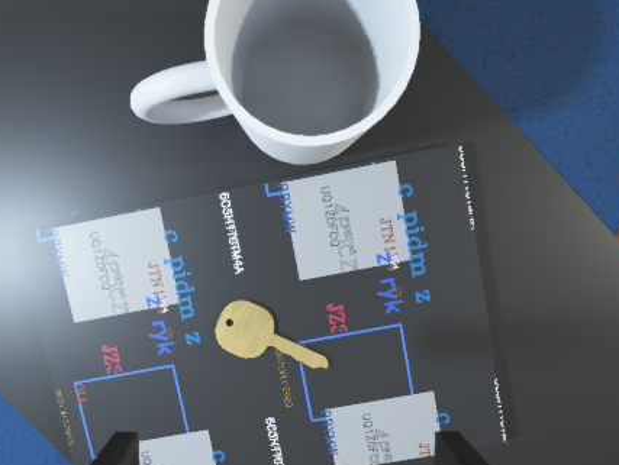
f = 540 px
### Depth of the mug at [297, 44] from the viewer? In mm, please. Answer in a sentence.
The distance from the camera to the mug at [297, 44] is 267 millimeters.

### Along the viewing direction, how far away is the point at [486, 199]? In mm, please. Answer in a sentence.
The z-distance from the camera to the point at [486, 199] is 280 millimeters.

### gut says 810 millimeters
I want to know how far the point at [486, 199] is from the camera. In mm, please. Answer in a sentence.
The depth of the point at [486, 199] is 280 millimeters.

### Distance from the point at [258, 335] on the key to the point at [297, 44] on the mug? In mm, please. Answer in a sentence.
The point at [297, 44] on the mug and the point at [258, 335] on the key are 142 millimeters apart.

